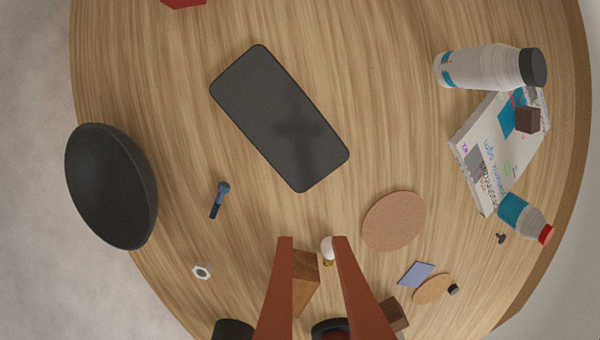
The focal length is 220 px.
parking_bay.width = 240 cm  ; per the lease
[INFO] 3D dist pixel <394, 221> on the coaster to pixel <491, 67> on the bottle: 20.4 cm
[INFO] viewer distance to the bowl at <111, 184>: 22.5 cm
